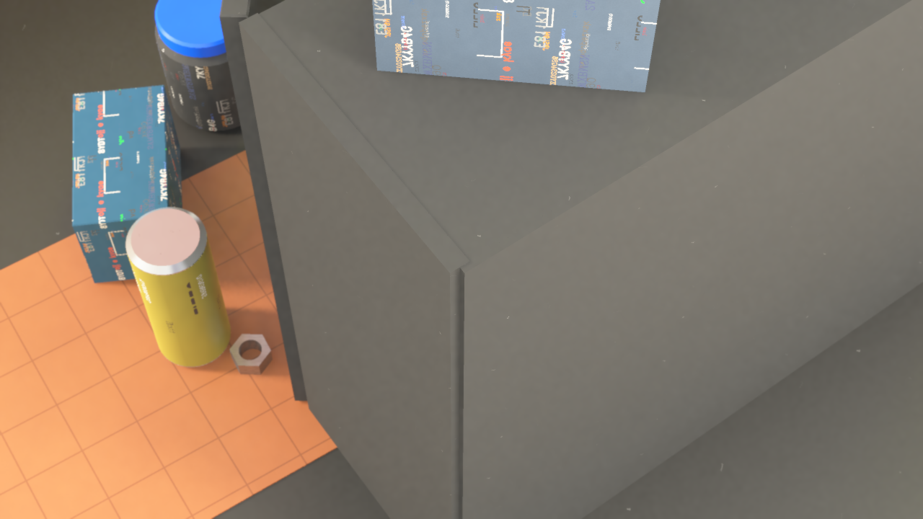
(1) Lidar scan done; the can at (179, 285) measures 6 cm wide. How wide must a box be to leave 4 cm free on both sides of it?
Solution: 14 cm.
